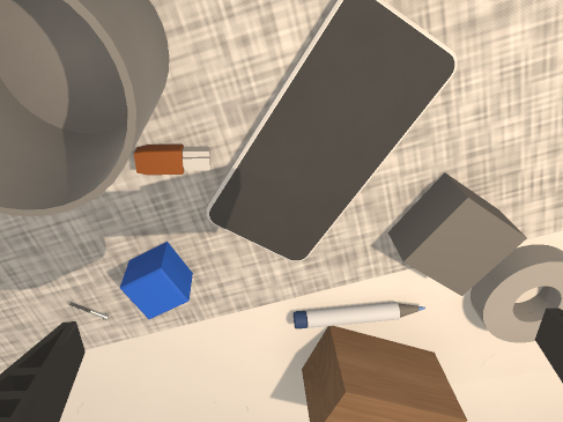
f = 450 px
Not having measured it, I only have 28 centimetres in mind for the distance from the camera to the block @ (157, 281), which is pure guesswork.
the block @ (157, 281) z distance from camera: 26.1 centimetres
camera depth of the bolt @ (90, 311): 30.3 centimetres
